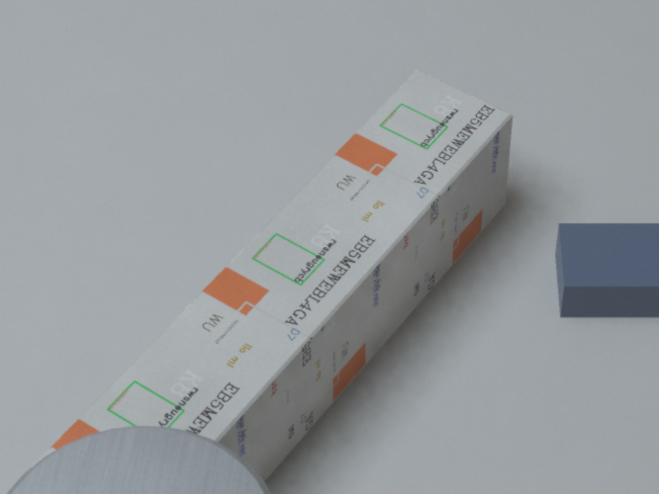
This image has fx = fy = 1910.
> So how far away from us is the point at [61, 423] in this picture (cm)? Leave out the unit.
58.5
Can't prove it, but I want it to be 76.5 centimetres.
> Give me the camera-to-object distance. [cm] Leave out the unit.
58.5
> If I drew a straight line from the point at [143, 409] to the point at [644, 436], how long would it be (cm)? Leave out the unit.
15.5
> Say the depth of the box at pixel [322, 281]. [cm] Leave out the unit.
56.3
